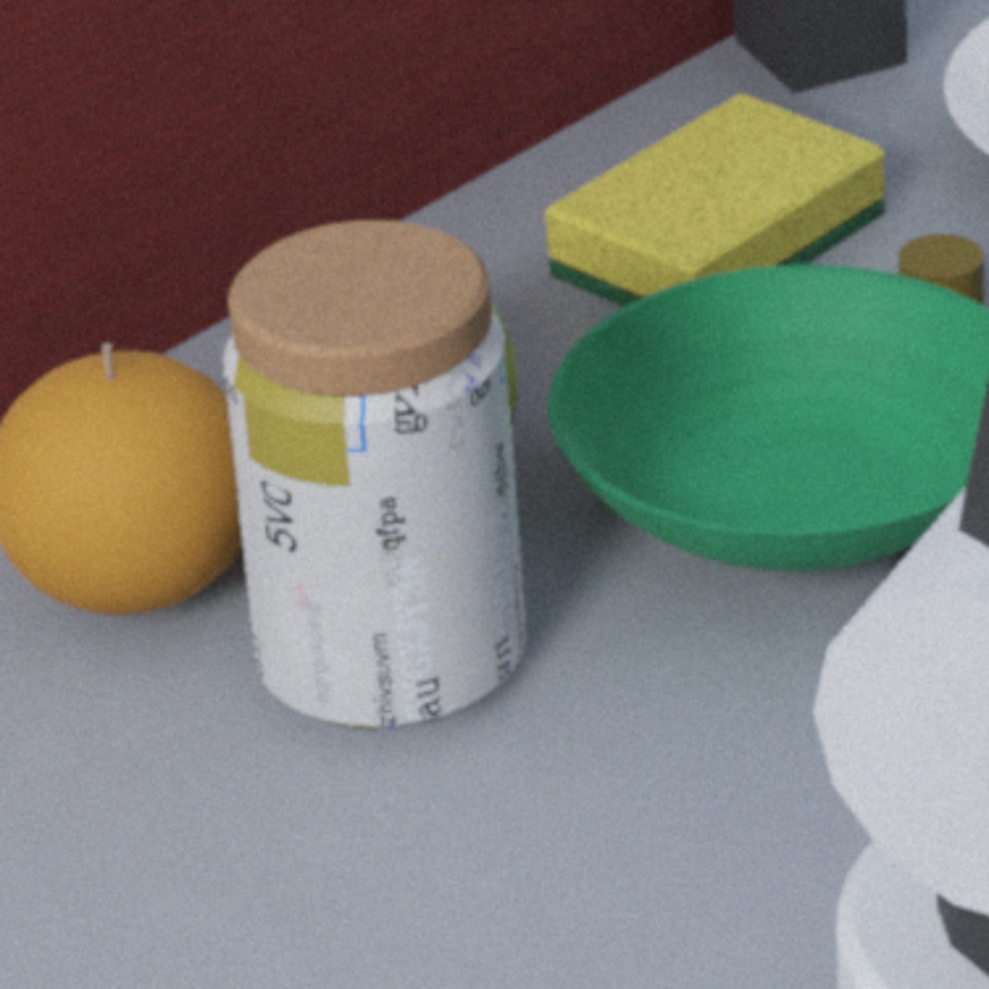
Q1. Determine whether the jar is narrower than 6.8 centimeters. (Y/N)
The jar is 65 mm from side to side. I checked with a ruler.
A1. Y

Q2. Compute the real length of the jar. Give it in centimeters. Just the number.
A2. 12.2

